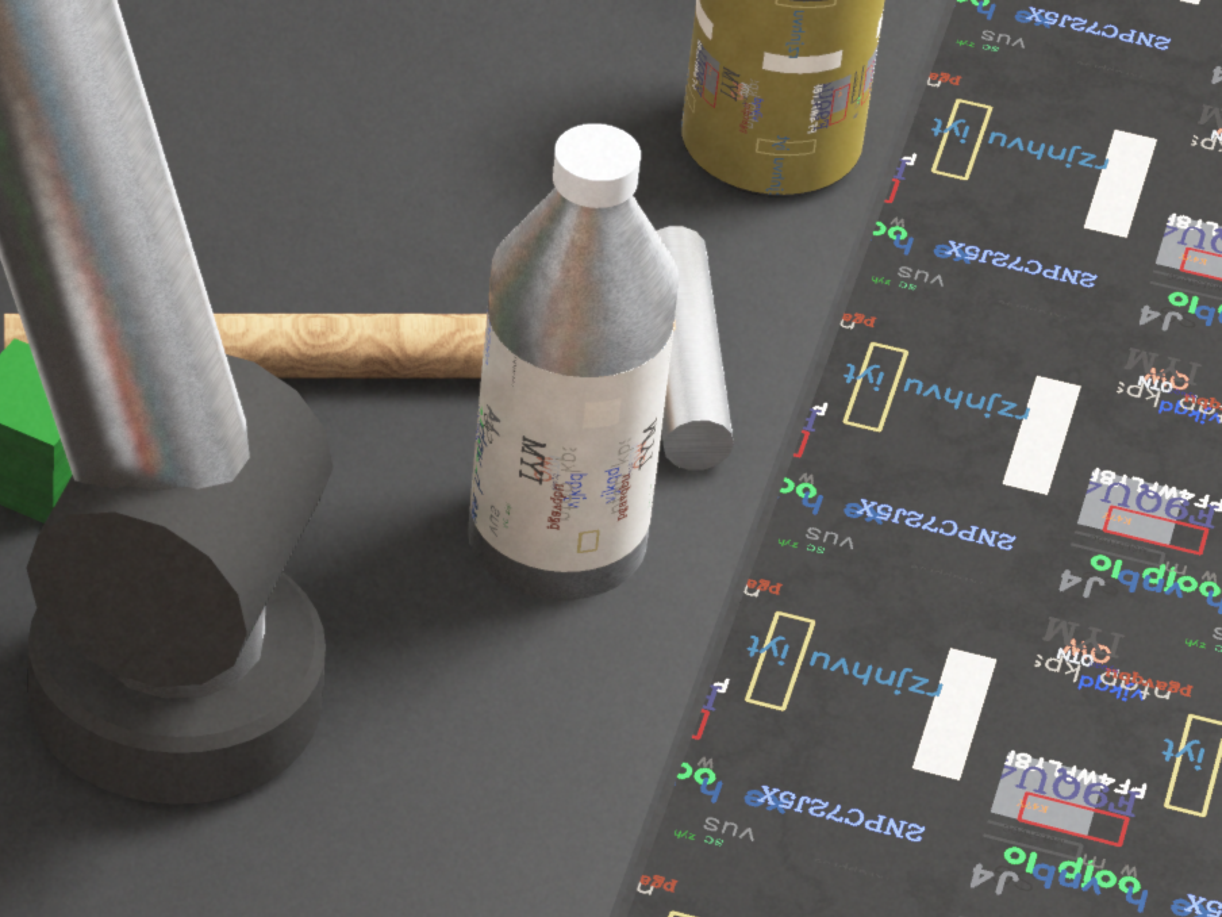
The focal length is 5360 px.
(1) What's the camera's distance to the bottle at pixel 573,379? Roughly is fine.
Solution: 6 feet.
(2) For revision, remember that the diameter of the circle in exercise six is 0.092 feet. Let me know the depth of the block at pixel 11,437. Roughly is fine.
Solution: 7 feet.
